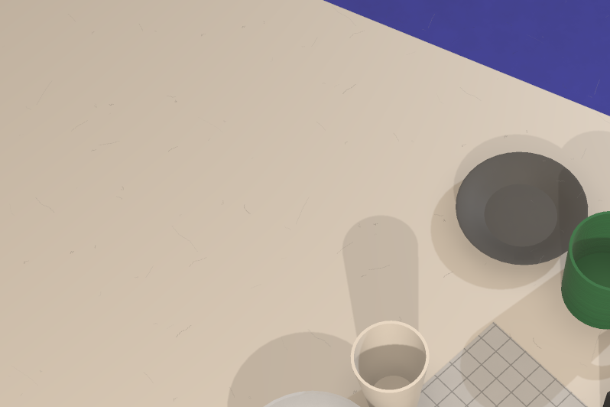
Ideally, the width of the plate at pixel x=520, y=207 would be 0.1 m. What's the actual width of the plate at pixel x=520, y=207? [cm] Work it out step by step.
Distance: about 131.2 cm
Edges: (467, 176), (570, 237)
Size in the image = sqrt((570 - 467)^2 + (237 - 176)^2) = 120 px
Focal length: about 1210 px
Real size = distance * size in the image / focal length = 131.2 * 120 / 1210 = 13.0 cm
